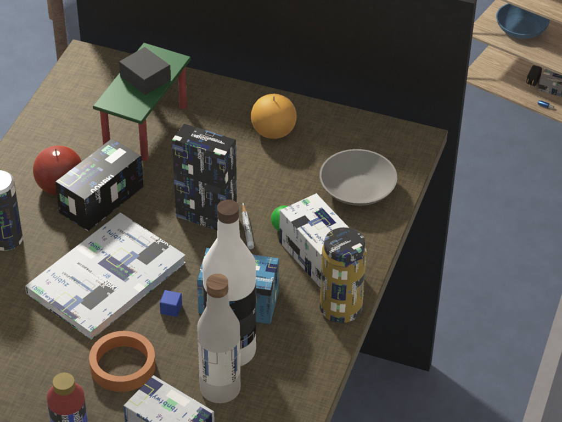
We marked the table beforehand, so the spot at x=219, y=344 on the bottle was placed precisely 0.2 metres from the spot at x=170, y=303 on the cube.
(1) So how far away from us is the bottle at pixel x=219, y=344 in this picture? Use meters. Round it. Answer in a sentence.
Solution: Seen from the camera, the bottle at pixel x=219, y=344 lies at a depth of 2.1 metres.
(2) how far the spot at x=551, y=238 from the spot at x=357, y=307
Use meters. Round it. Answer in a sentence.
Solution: The straight-line distance between the spot at x=551, y=238 and the spot at x=357, y=307 is 1.2 metres.
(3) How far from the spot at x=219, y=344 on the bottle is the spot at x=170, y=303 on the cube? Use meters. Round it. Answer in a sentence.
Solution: From the spot at x=170, y=303 on the cube to the spot at x=219, y=344 on the bottle it is 0.2 metres.
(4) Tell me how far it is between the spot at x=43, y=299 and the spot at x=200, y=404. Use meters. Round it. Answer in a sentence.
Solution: The 3D distance between the spot at x=43, y=299 and the spot at x=200, y=404 comes to 0.3 metres.
